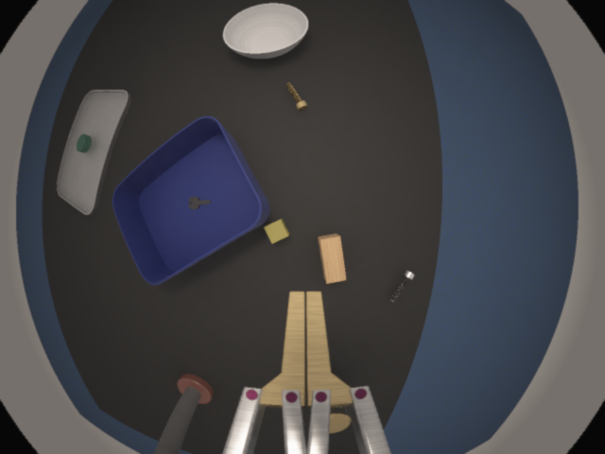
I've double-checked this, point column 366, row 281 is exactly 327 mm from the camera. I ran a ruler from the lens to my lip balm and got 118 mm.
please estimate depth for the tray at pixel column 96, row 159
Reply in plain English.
It's 300 mm away.

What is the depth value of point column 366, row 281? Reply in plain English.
From what you told me, 327 mm.

